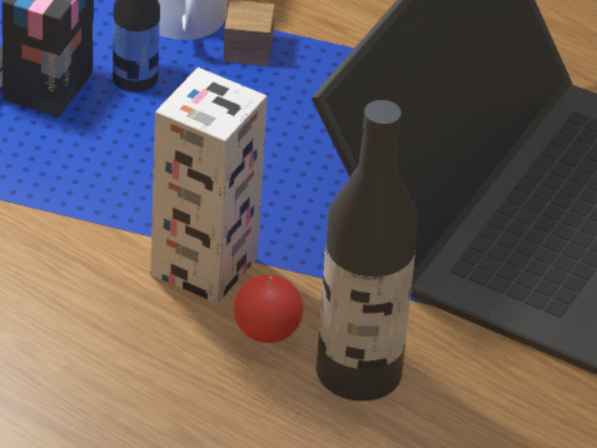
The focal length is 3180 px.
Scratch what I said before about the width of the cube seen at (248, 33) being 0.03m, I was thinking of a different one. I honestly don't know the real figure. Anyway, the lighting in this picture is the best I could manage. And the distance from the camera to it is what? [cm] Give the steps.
Actual span ~ 4.6 cm
Edge pixels: (224, 30), (271, 35)
Apparent span = sqrt((271 - 224)**2 + (35 - 30)**2) = 47 px
Distance from the camera = focal length * actual span / apparent span = 3180 * 4.6 / 47 = 311.2 cm
